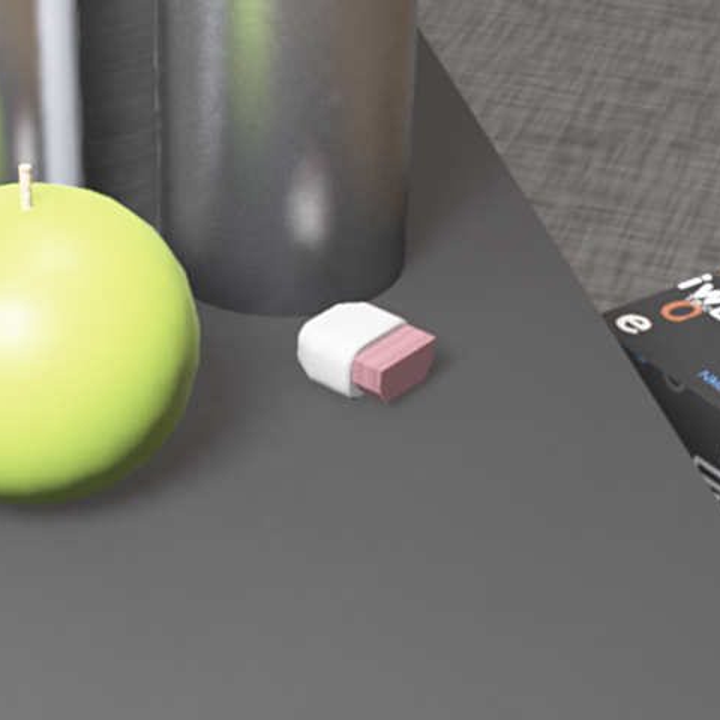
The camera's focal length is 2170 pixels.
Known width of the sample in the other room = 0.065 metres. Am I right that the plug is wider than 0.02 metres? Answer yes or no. Yes
